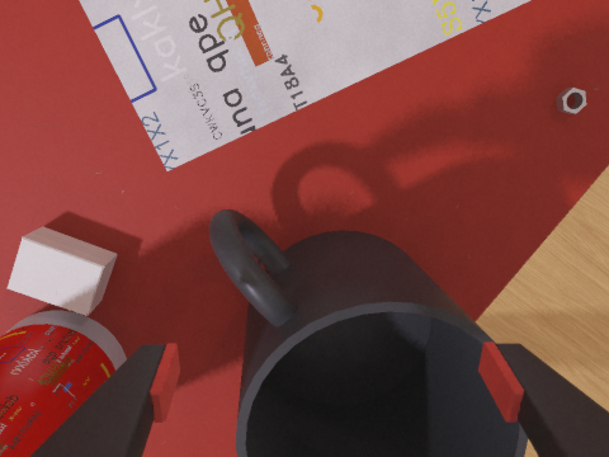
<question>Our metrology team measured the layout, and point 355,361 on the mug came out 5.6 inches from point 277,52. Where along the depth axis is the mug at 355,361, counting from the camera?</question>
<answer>Approx. 9.1 inches</answer>
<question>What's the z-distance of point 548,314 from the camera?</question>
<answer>Approx. 41.5 inches</answer>
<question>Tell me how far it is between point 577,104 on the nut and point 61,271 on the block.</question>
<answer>Approx. 8.9 inches</answer>
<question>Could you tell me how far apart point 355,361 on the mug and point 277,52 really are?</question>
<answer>5.6 inches</answer>
